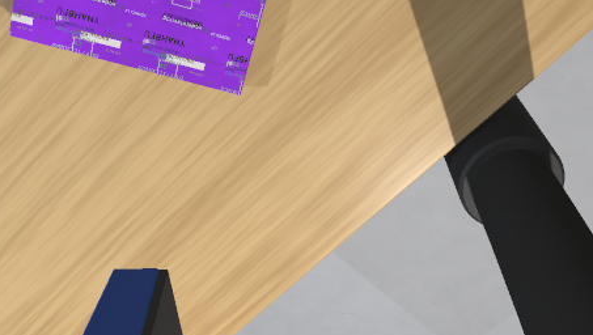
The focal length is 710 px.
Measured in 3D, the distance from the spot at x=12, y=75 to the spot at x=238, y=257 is 24 cm.
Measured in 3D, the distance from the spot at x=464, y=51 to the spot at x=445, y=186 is 112.4 cm.
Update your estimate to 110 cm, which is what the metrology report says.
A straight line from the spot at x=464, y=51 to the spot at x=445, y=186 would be 110 cm long.
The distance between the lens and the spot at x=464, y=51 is 53.3 cm.
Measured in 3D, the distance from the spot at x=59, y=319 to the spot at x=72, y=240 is 8.8 cm.
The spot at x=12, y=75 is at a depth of 54.8 cm.
